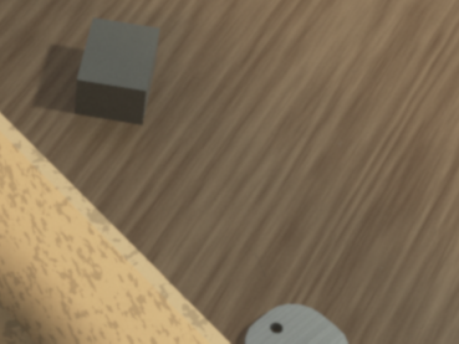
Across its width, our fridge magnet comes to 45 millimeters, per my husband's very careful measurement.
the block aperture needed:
24 millimeters
